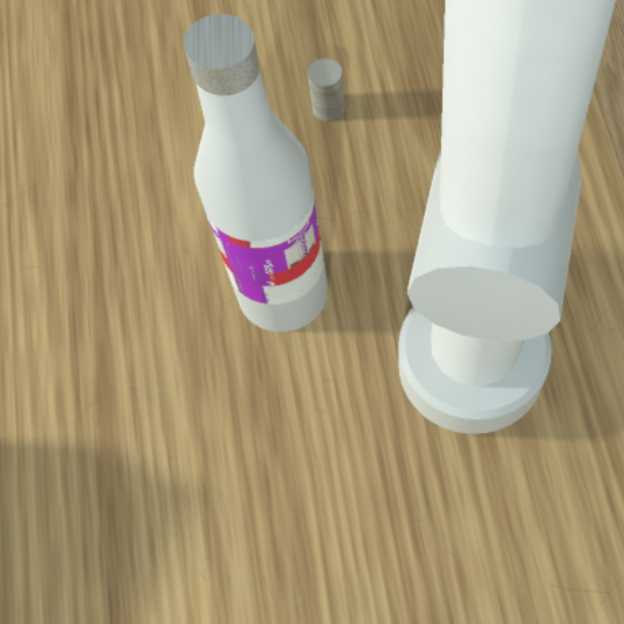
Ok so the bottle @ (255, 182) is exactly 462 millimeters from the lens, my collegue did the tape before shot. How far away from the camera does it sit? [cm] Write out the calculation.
Depth ≈ 46.2 cm (your figure)
There's nothing to calculate: the depth is 46.2 cm.
